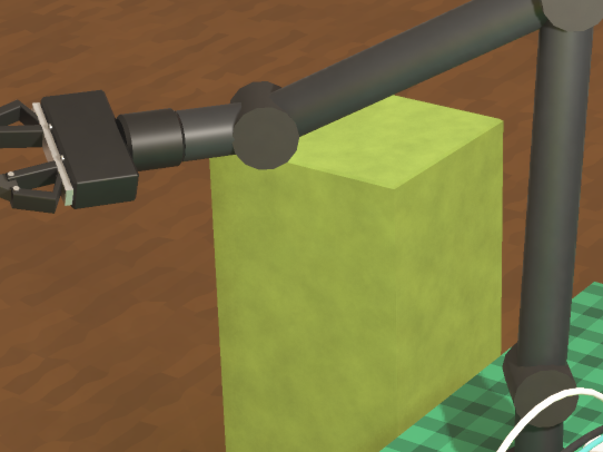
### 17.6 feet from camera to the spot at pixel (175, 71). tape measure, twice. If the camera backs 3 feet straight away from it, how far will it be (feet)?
20.6 feet

